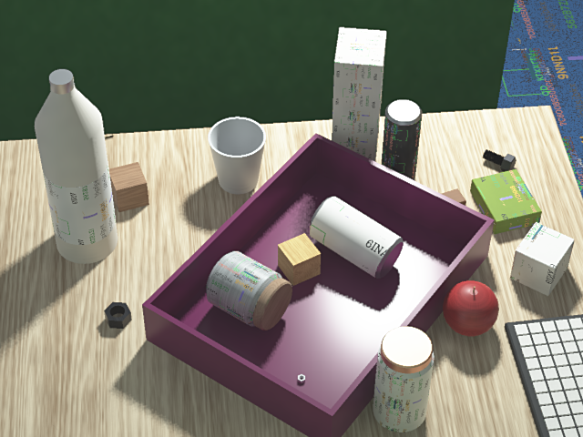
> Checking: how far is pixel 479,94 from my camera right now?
2.49 m
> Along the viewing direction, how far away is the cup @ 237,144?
1.99 m
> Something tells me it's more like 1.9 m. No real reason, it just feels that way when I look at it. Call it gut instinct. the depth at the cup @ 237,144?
1.99 m
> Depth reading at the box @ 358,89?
1.89 m
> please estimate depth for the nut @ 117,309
1.82 m
